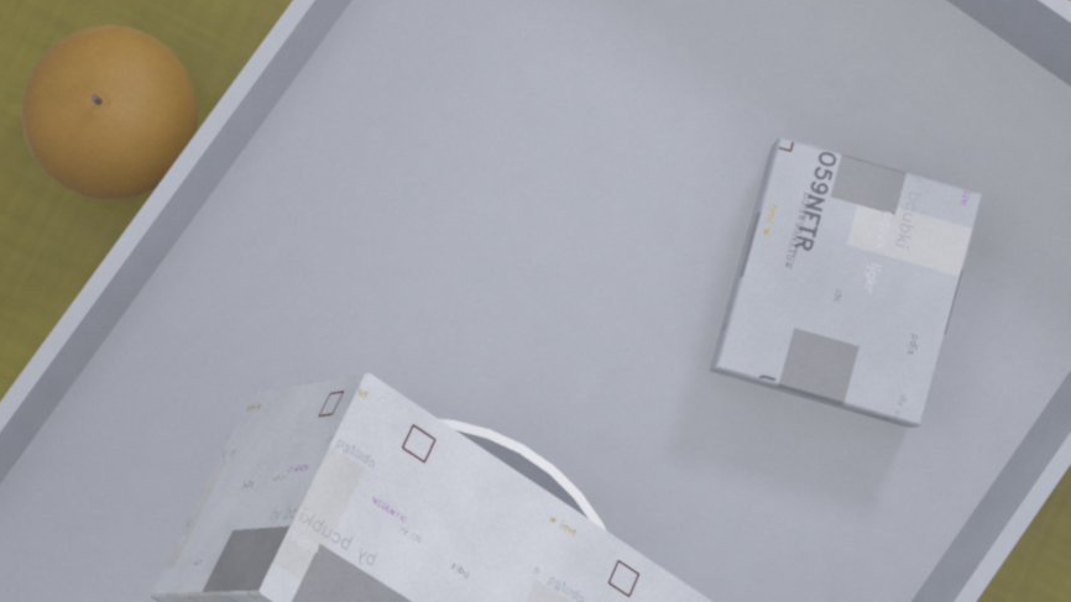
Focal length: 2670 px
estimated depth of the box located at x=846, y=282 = 37 inches
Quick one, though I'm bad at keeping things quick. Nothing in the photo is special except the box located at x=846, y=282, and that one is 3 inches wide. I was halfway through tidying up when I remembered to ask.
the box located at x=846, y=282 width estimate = 3 inches
